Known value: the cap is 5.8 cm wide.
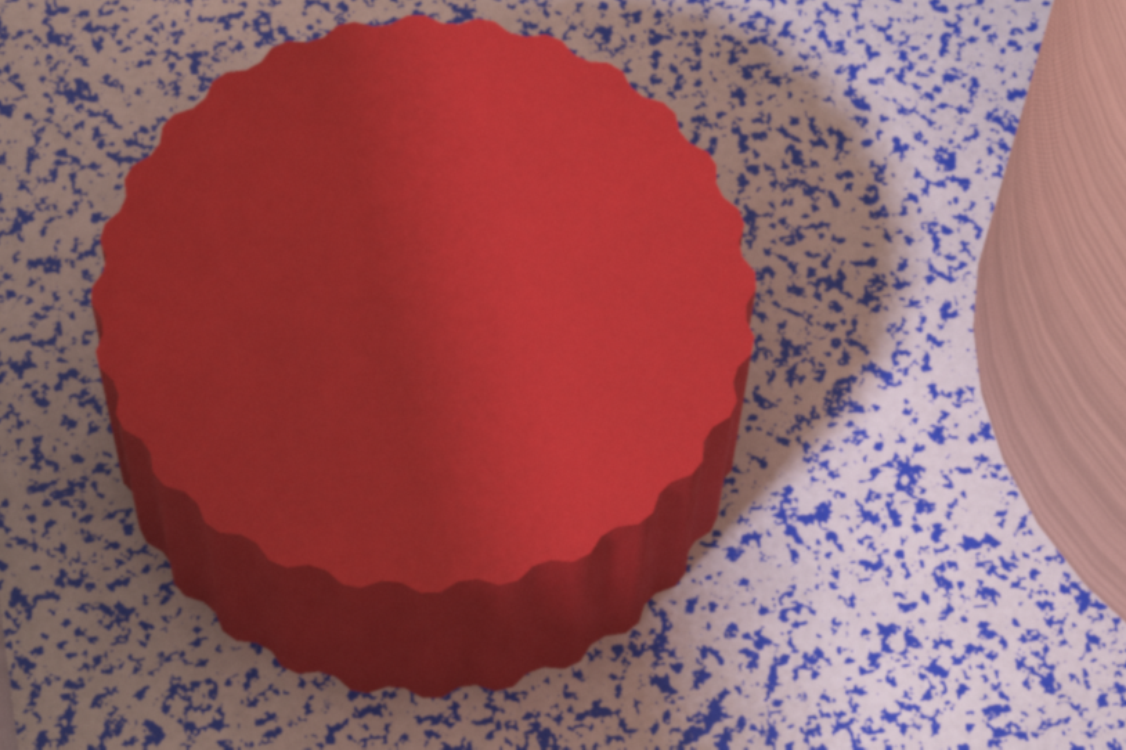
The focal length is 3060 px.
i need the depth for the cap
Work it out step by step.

Actual span ~ 5.8 cm (as stated)
Edge pixels: (105, 395), (750, 316)
Span in the image = sqrt((750 - 105)**2 + (395 - 316)**2) = 650 px
Depth = focal length * actual span / span in the image = 3060 * 5.8 / 650 = 27.3 cm
